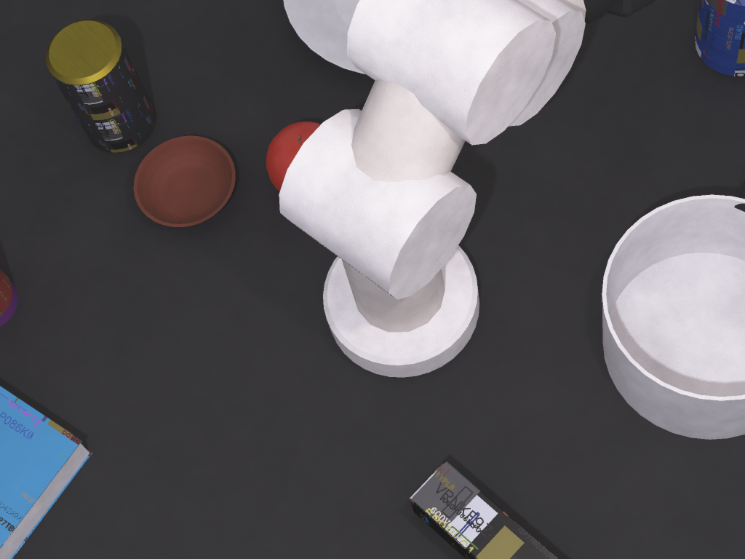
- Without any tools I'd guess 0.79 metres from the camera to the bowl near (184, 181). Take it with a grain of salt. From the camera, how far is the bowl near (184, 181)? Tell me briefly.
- It's about 1.3 metres away.
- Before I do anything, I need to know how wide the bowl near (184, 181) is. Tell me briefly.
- 0.09 metres
